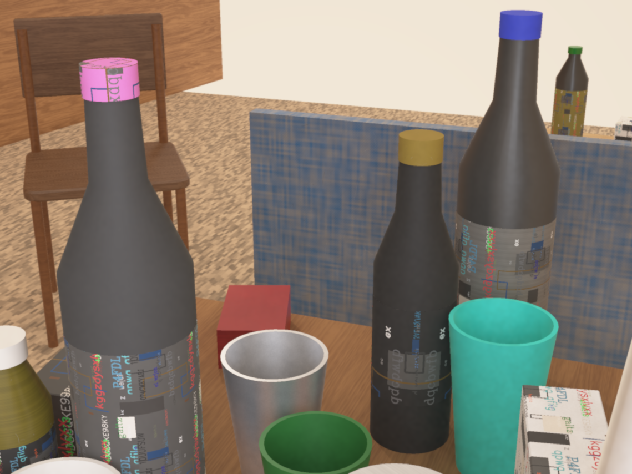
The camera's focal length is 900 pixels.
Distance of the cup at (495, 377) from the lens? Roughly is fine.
58 cm
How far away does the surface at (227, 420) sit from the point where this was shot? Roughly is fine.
70 cm
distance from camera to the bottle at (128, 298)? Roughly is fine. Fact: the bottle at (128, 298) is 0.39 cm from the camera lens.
About 48 cm, going by the photo. Is 0.39 cm a typo?
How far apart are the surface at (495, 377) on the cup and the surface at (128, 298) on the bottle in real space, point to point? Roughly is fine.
25 cm
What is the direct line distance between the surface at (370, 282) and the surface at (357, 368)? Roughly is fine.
29 cm
